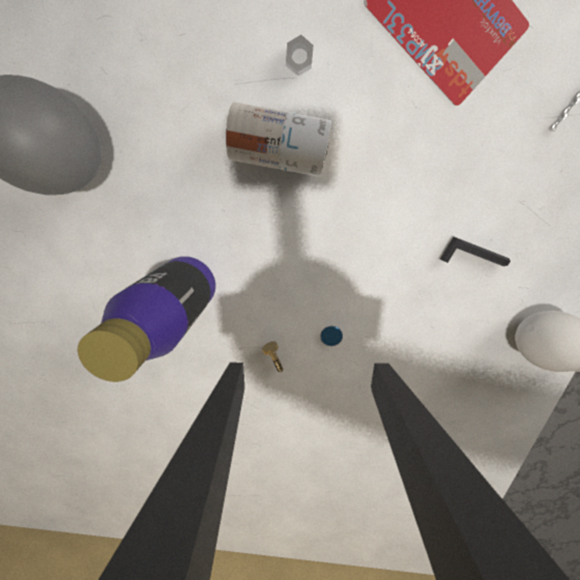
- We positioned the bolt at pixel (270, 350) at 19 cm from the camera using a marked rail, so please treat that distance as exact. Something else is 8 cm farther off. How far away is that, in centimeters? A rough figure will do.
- 27 cm
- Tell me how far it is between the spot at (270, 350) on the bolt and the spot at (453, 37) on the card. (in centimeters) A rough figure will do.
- 19 cm
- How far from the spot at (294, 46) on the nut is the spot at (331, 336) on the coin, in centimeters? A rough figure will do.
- 16 cm
